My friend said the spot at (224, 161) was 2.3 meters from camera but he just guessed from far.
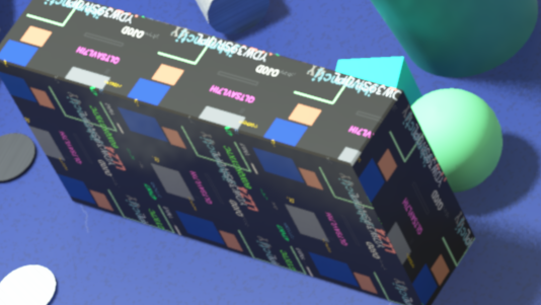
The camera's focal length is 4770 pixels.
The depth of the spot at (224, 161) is 1.79 meters.
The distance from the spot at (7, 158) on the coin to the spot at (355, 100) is 0.22 meters.
